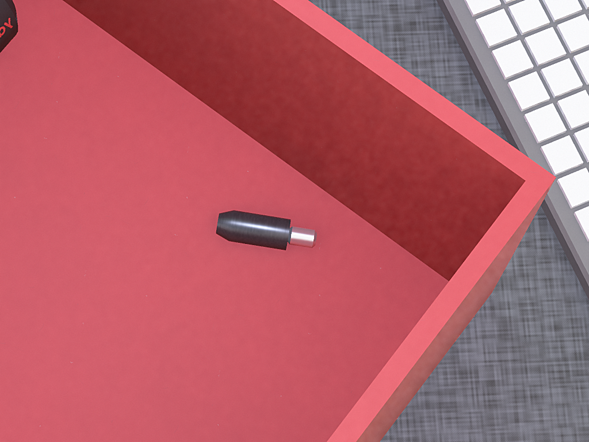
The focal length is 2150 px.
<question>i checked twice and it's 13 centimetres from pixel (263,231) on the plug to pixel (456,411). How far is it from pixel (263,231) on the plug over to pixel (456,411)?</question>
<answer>13 centimetres</answer>
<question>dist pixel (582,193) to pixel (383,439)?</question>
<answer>about 16 centimetres</answer>
